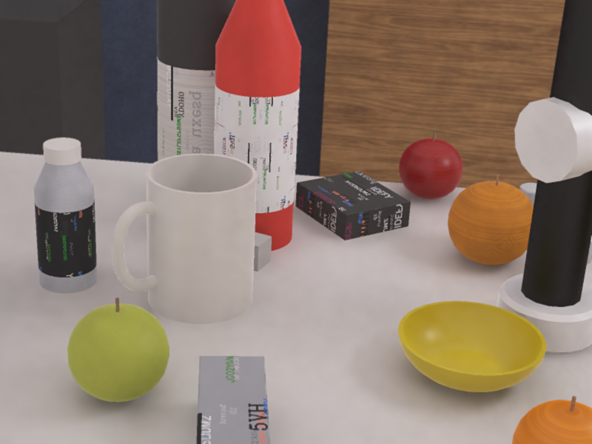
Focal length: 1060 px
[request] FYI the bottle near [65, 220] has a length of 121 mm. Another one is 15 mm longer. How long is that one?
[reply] 136 mm
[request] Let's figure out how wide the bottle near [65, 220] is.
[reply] 44 mm
